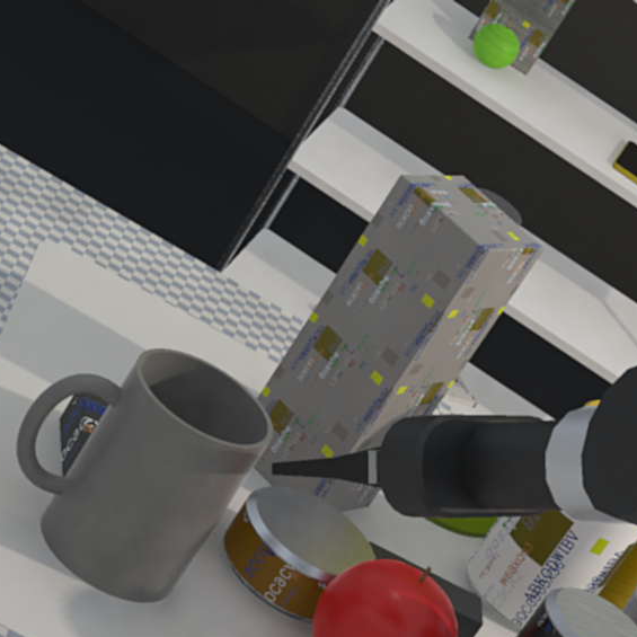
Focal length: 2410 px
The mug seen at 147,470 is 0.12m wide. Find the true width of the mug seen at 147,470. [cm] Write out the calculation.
True span ≈ 12.0 cm, as given
There's nothing to calculate: the width is 12.0 cm.
